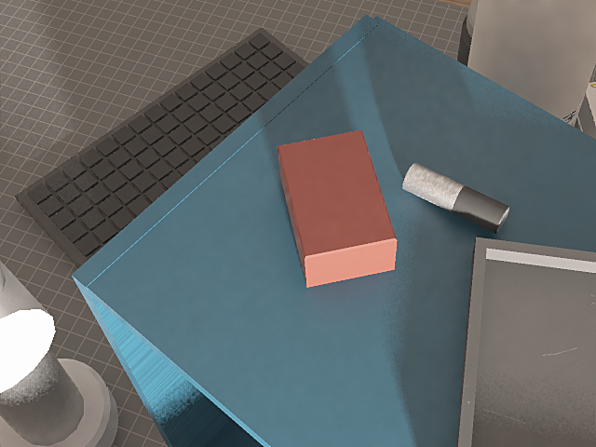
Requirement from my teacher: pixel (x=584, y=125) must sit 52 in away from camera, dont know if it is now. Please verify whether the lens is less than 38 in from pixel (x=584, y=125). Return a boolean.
True
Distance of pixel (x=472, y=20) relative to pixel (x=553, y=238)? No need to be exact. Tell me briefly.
Around 14 in.
